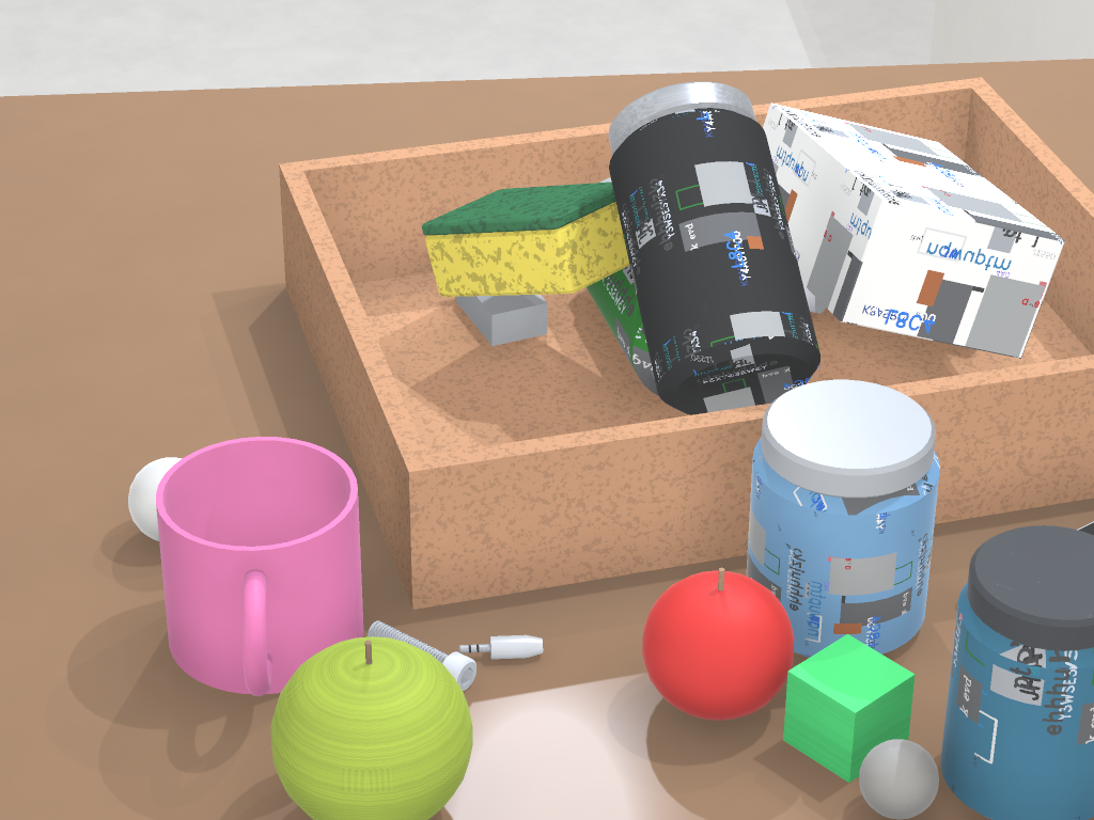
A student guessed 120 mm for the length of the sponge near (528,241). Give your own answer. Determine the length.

103 mm.

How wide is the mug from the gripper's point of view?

85 mm.

